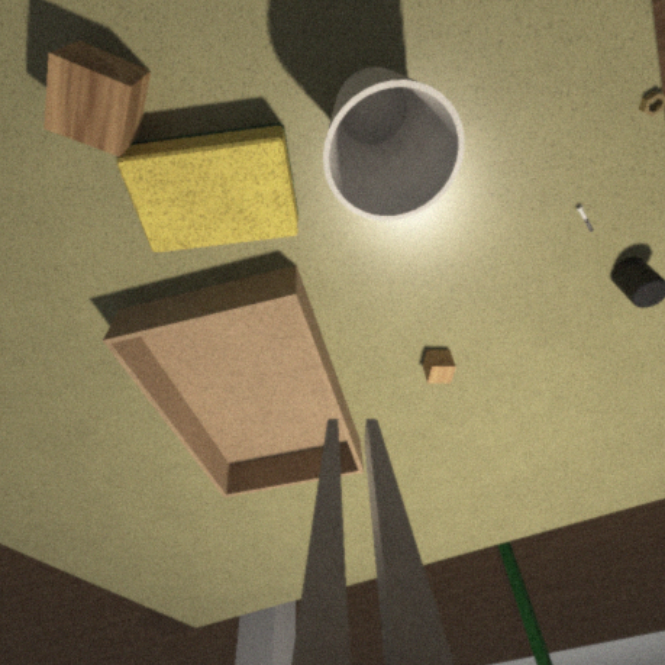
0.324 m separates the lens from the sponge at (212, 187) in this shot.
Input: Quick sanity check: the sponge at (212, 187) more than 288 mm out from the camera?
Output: yes
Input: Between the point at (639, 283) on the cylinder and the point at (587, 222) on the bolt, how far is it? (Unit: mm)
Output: about 71 mm
